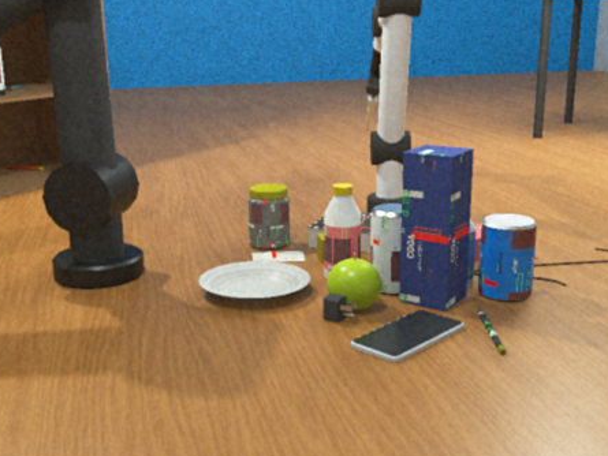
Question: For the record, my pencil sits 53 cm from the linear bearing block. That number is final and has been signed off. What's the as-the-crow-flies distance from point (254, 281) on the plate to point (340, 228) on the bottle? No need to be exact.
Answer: 15 cm

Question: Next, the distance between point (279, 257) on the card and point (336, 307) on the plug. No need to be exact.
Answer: 30 cm

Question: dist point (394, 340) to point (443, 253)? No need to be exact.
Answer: 16 cm

